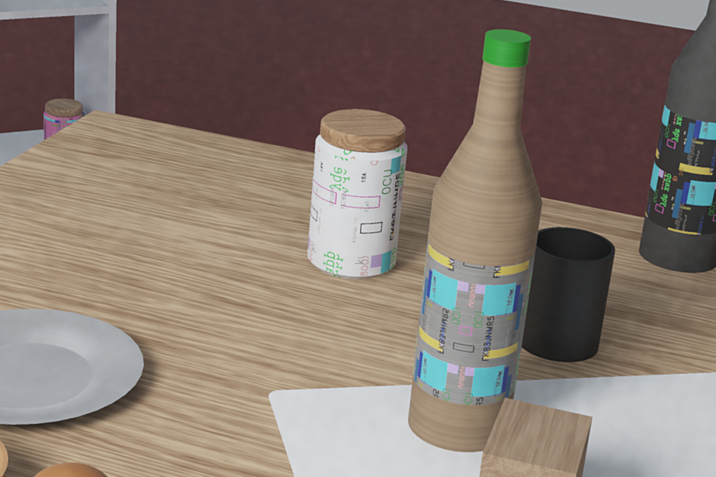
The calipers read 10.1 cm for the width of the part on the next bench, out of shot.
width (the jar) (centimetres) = 8
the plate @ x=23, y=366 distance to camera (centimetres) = 110.7
